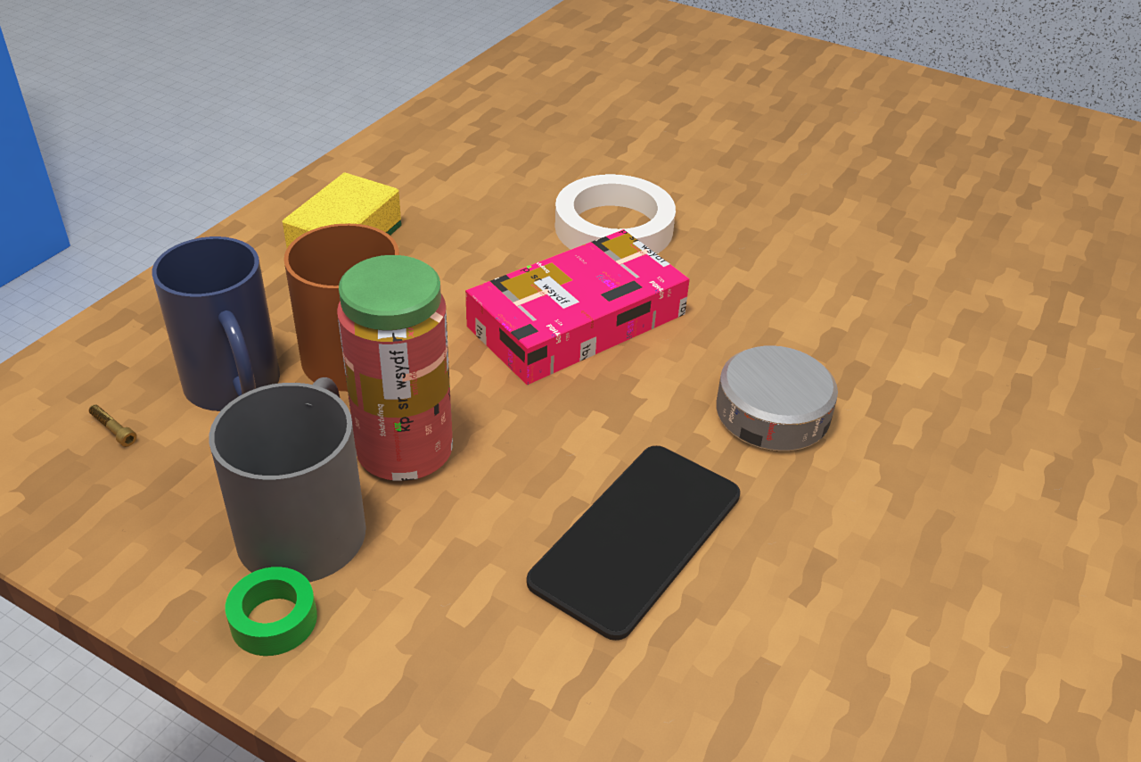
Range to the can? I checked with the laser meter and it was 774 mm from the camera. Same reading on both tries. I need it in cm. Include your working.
Distance from the camera ≈ 77.4 cm (from the question)
There's nothing to calculate: the depth is 77.4 cm.
